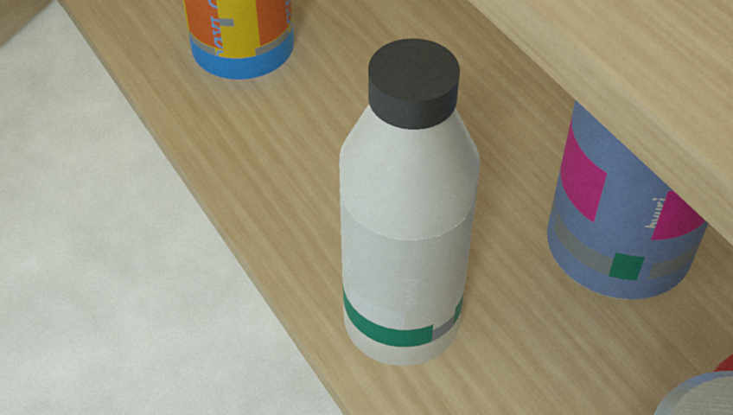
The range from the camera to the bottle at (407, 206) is 354 millimeters.
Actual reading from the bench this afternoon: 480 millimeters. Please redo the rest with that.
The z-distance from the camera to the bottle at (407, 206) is 480 millimeters.
